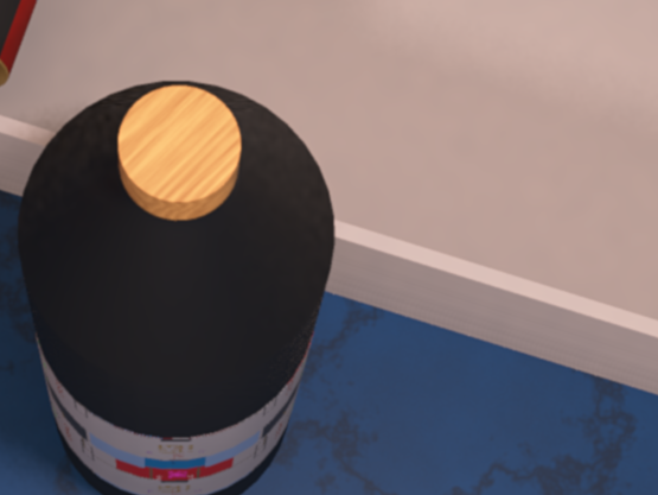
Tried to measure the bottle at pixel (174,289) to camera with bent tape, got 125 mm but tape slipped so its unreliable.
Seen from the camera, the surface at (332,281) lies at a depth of 871 mm.
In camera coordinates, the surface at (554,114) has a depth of 908 mm.
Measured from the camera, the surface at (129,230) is 597 mm away.
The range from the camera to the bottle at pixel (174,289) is 607 mm.
